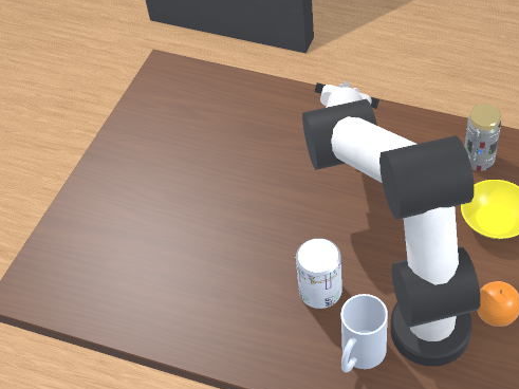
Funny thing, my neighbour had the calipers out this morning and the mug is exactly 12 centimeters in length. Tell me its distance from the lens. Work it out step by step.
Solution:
Physical span = 12.0 cm (given)
Edge pixels: (364, 294), (364, 368)
Span in pixels = 368 - 294 = 74 px
Focal length ≈ 910 px
Distance = focal length · physical span / span in pixels = 910 · 12.0 / 74 = 147.6 cm
